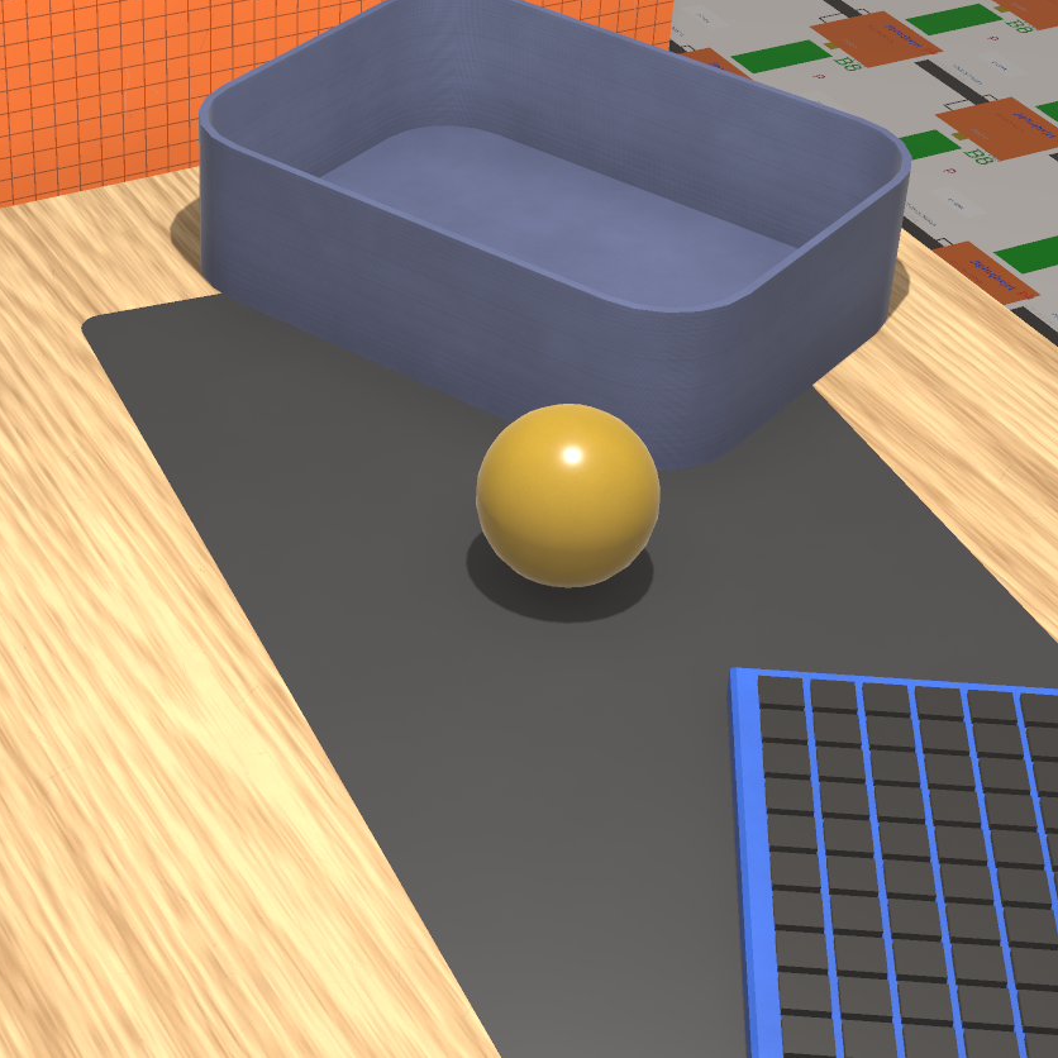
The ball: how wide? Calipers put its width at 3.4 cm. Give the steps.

Real size ≈ 3.4 cm (as stated)
No estimate is needed, so the answer is 3.4 cm.
